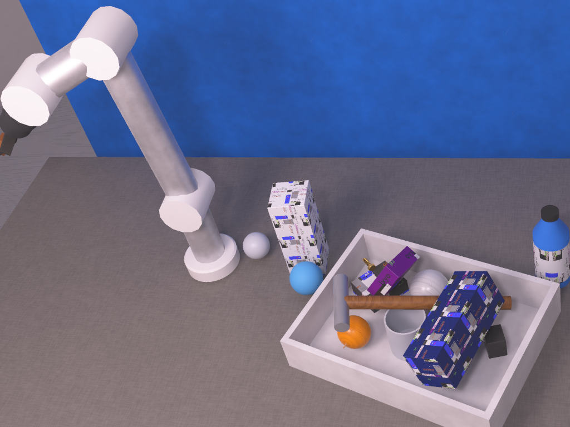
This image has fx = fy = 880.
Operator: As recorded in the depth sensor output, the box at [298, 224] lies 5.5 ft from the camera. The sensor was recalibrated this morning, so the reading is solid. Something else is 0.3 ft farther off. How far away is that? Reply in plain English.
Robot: That comes to 5.8 ft.
